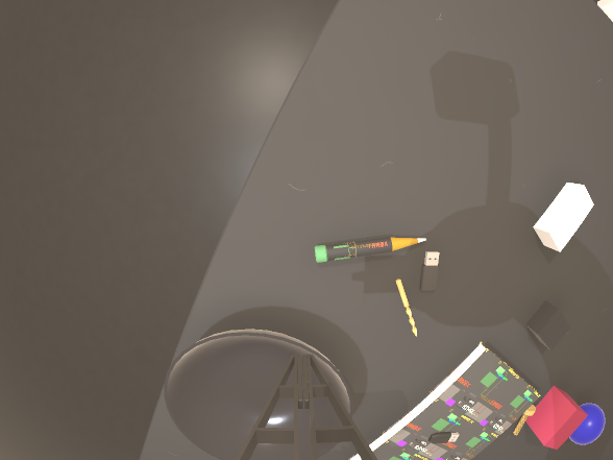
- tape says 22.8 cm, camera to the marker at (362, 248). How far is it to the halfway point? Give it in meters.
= 0.114
